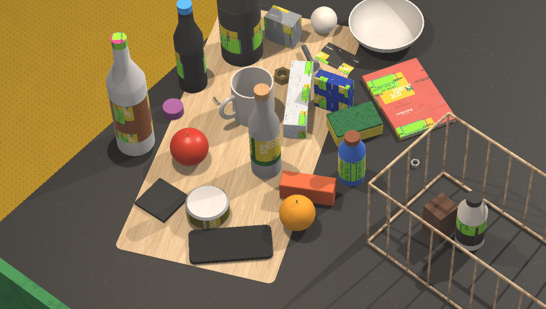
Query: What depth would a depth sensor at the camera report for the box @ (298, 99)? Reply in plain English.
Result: Somewhere near 2.91m.
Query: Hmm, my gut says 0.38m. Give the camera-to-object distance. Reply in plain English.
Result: The box @ (298, 99) sits about 2.91m away.
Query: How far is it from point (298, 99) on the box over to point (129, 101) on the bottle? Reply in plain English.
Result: approx 0.36m
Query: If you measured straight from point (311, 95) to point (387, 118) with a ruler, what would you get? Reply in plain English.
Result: Somewhere around 0.17m.
